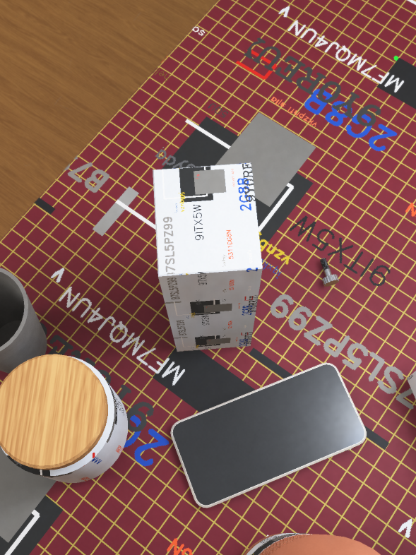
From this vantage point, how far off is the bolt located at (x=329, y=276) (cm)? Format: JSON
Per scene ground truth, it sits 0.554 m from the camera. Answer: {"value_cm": 55.4}
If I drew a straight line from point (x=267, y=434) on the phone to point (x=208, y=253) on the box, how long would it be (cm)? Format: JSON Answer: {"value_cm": 18.9}
